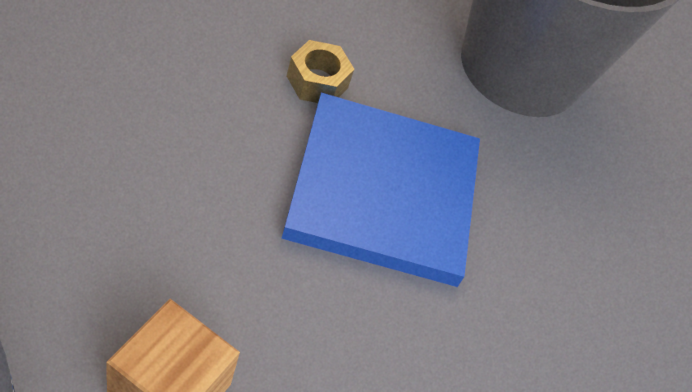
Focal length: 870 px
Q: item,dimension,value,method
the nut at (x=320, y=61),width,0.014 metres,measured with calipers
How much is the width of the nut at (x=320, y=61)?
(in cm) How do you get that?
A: Actual size = 1.4 cm (your figure)
There's nothing to calculate: the width is 1.4 cm.
